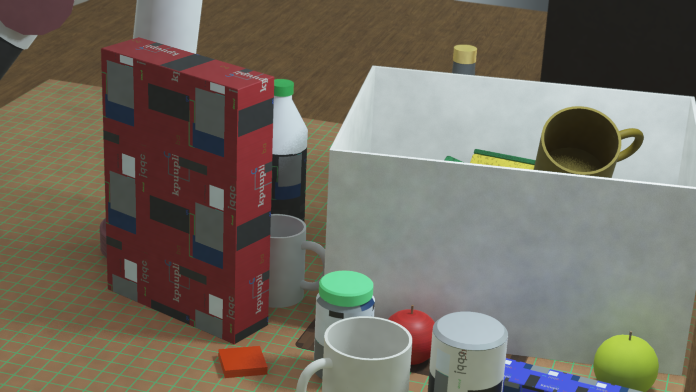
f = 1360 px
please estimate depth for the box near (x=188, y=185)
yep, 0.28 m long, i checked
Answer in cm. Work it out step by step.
True span ≈ 28.0 cm, as given
Endpoints: (181, 321), (188, 51)
Apparent span = √((188 − 181)² + (321 − 51)²) = 270 px
Depth = focal length × true span / apparent span = 1360 × 28.0 / 270 = 141.0 cm
